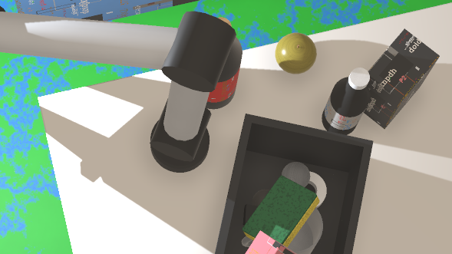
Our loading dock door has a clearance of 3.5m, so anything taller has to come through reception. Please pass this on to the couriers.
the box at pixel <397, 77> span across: 0.08m
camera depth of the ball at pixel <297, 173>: 2.15m
